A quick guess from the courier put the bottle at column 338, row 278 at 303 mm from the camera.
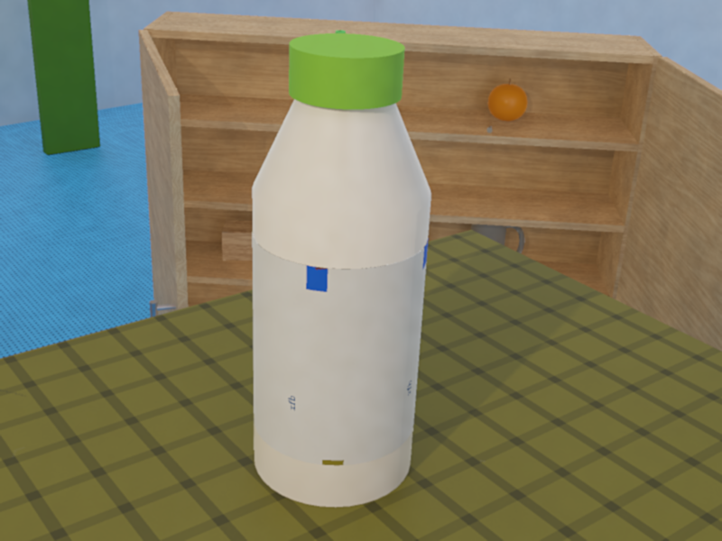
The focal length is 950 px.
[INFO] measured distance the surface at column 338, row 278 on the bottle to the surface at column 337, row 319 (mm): 12
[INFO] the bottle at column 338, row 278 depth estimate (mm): 247
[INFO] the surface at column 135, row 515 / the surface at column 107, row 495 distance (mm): 13
